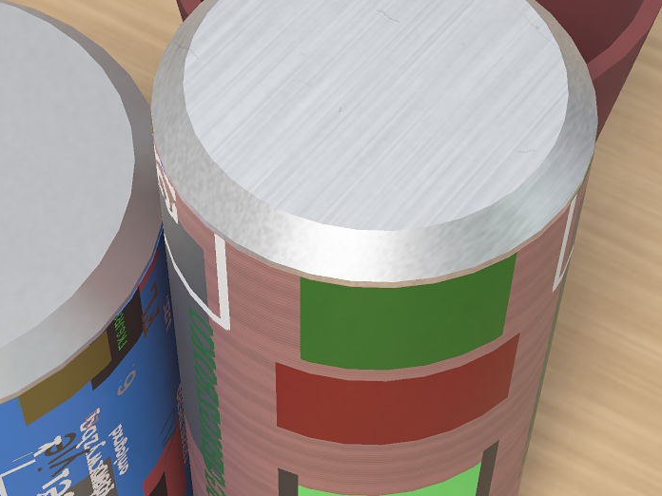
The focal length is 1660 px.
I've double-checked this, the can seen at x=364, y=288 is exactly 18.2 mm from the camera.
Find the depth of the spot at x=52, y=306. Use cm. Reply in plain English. Depth: 20.3 cm.
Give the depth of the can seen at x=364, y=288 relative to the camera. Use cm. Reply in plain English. It looks closer to 18.2 cm, so I'd double-check that 18.2 mm.
